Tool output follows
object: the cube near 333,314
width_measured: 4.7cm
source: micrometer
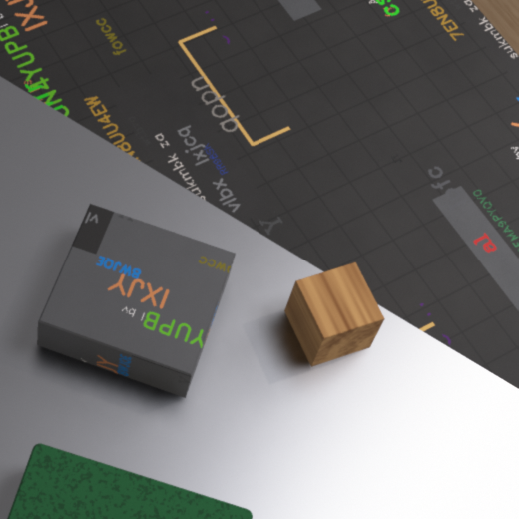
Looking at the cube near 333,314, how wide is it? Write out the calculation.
Physical size ~ 4.7 cm (given)
Answer: 4.7 cm
